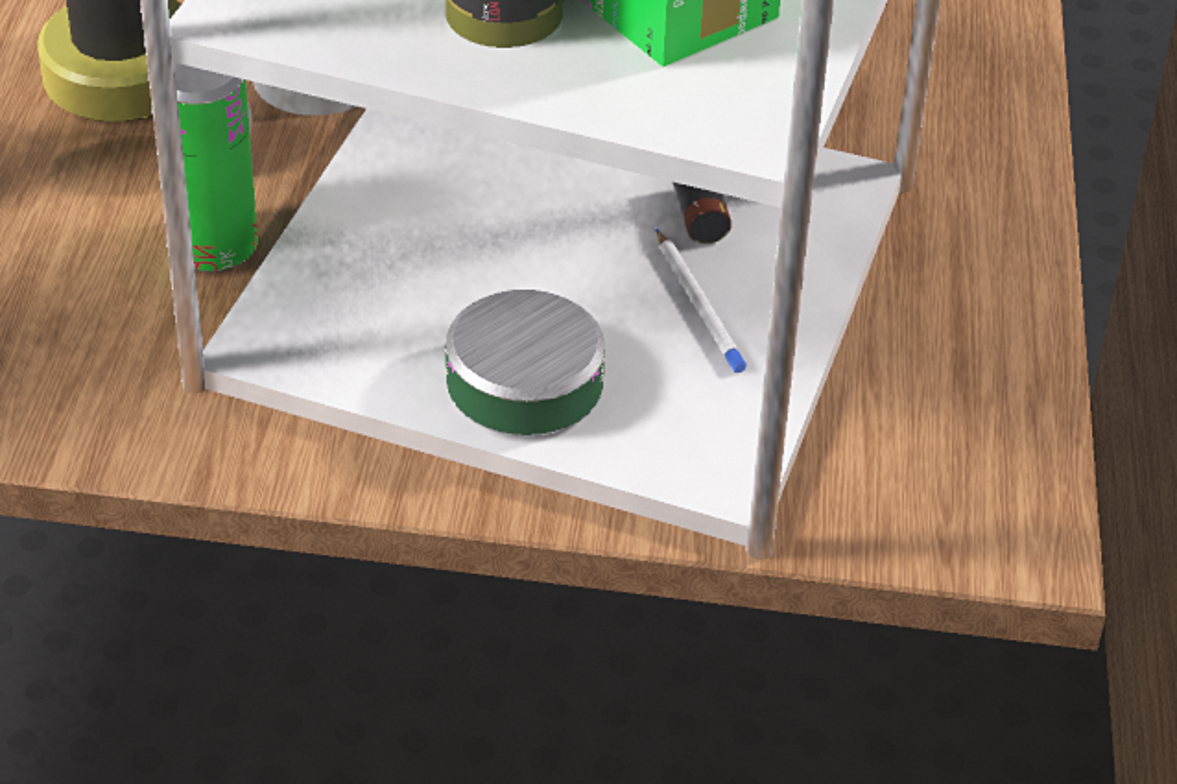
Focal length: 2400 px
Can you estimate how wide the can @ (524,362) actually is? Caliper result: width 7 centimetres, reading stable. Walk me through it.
True span ≈ 7.0 cm (as stated)
So the width is 7.0 cm.
